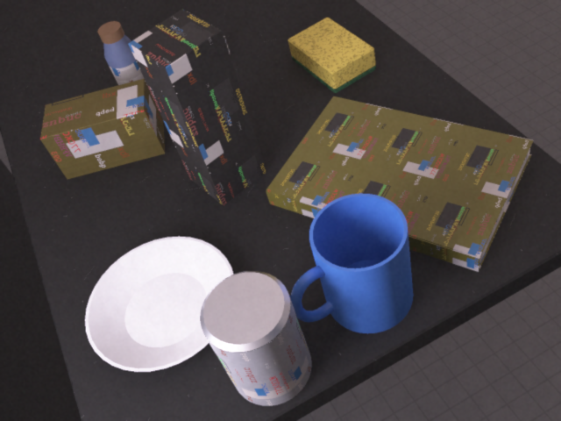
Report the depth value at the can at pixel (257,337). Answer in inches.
approx. 19 in
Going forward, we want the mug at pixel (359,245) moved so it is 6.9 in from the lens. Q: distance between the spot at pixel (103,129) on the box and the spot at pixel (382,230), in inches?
approx. 14.6 in
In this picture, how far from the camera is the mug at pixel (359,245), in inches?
approx. 24.2 in
